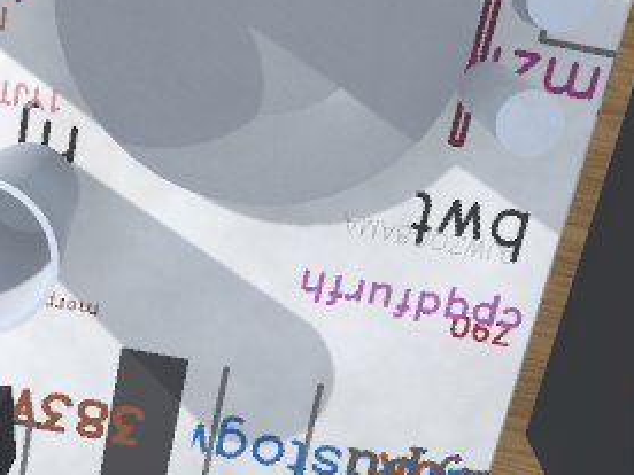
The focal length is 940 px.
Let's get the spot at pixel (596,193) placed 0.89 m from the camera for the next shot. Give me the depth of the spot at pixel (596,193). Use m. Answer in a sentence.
Its depth is about 1.318 meters.
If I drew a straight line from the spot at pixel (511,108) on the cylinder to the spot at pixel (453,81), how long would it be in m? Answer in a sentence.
My estimate is 0.059 meters.
